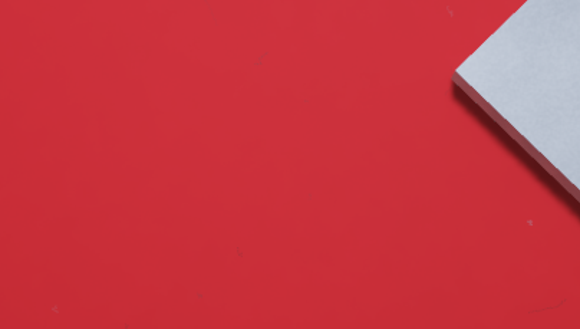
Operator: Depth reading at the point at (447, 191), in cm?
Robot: 16 cm
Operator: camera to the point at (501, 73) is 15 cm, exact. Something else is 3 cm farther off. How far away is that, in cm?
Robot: 18 cm
